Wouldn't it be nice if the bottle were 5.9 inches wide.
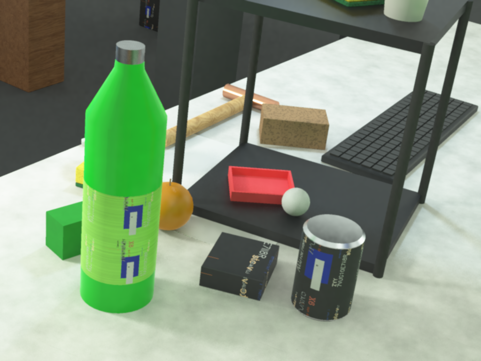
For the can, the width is 2.8 inches.
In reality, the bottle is 3.4 inches wide.
